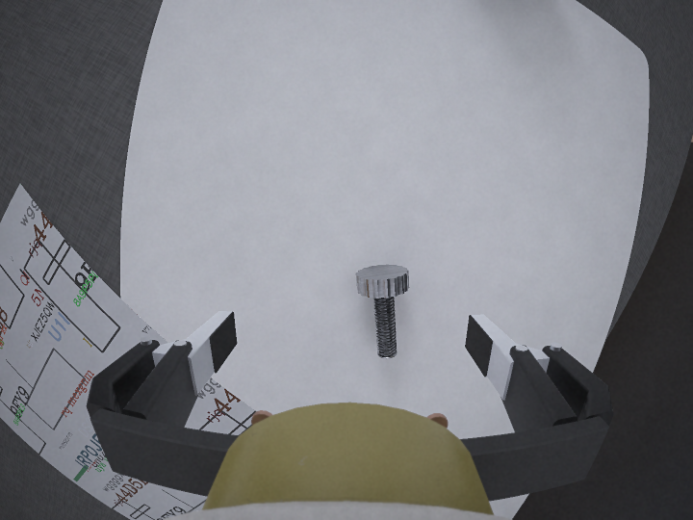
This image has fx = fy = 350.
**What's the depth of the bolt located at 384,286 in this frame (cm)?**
17.5cm

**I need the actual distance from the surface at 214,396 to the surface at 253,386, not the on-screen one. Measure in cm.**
2.8cm

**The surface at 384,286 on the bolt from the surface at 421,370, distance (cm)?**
8.5cm

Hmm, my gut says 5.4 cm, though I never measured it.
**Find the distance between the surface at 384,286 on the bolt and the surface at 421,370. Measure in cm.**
8.5cm

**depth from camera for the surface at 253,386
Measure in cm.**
20.7cm

